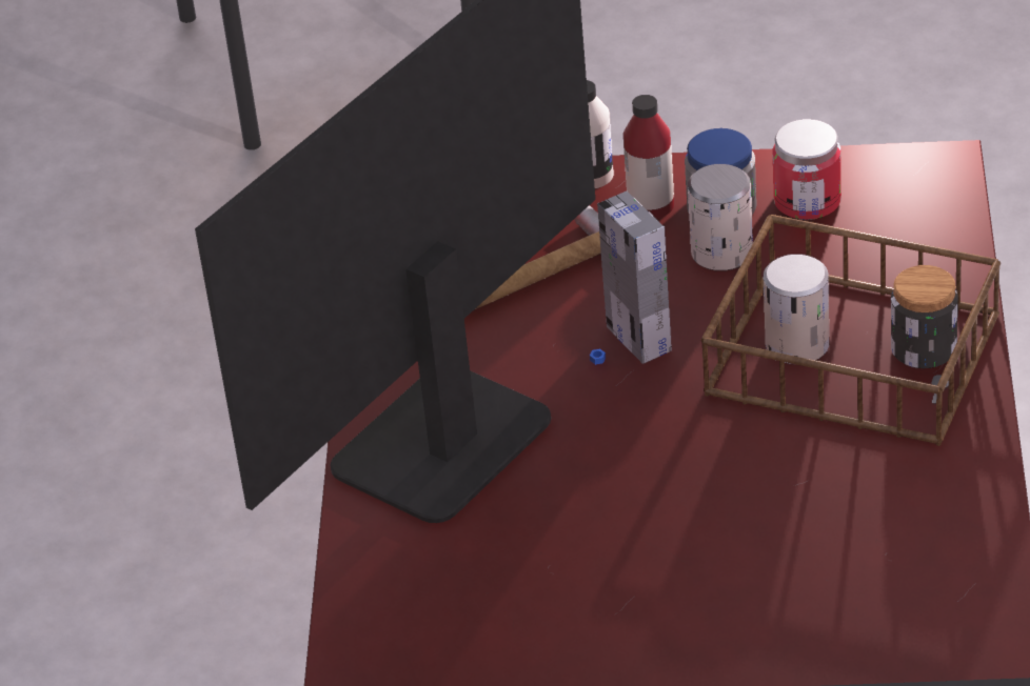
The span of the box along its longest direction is 20 cm.
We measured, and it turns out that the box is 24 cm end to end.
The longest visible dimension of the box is 24 cm.
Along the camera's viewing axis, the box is 436 cm out.
